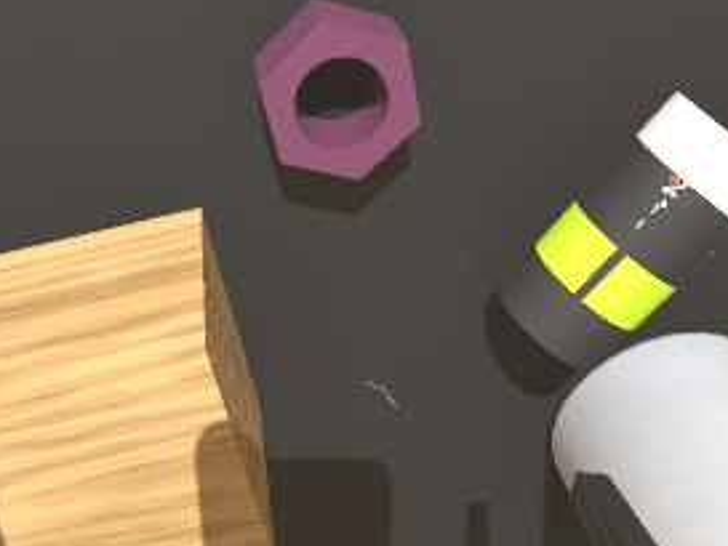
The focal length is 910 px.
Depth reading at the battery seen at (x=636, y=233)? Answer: The range from the camera to the battery seen at (x=636, y=233) is 17.3 centimetres.
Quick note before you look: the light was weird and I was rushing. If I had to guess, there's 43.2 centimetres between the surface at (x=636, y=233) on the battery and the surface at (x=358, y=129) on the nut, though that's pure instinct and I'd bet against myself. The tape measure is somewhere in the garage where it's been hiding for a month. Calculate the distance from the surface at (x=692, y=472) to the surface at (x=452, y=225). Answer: The straight-line distance between the surface at (x=692, y=472) and the surface at (x=452, y=225) is 6.8 centimetres.
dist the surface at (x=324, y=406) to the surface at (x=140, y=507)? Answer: Straight-line distance, the surface at (x=324, y=406) to the surface at (x=140, y=507): 6.5 centimetres.
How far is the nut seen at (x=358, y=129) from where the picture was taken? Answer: Relative to the camera, the nut seen at (x=358, y=129) sits at a depth of 17 centimetres.
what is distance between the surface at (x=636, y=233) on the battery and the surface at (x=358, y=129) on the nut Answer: The surface at (x=636, y=233) on the battery and the surface at (x=358, y=129) on the nut are 5.4 centimetres apart.
